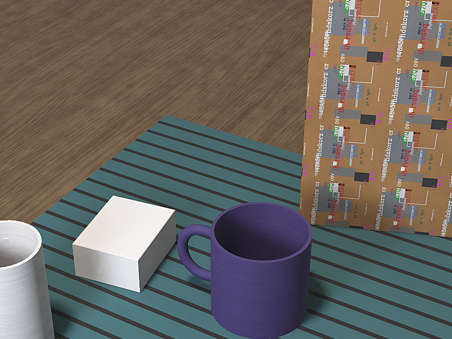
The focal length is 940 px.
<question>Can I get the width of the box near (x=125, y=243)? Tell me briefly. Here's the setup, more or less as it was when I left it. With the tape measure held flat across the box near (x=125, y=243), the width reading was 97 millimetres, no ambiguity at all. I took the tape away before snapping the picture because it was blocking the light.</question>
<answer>The width across the box near (x=125, y=243) works out to 97 millimetres.</answer>
